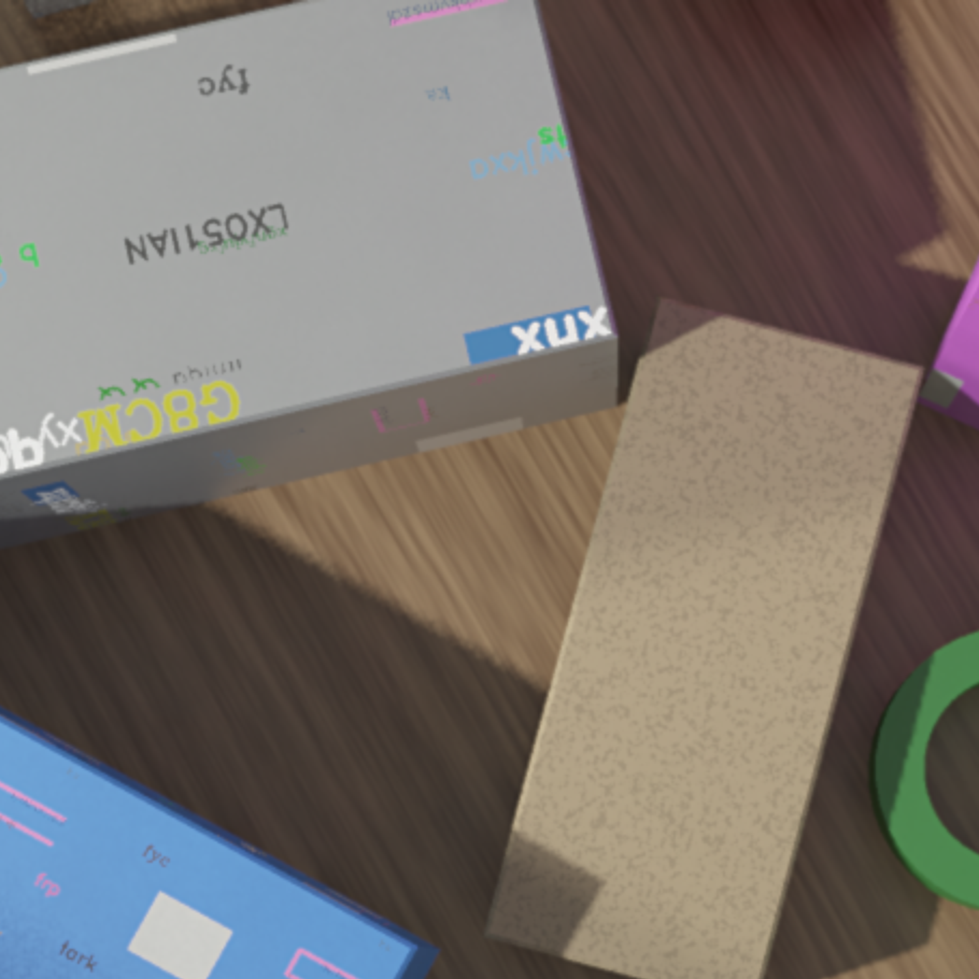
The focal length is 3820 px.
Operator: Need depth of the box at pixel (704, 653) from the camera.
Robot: approx. 0.617m
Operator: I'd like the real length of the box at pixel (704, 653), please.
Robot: approx. 0.107m
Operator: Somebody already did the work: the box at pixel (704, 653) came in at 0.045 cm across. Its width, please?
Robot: It looks closer to 0.045m, so I'd double-check that 0.045 cm.
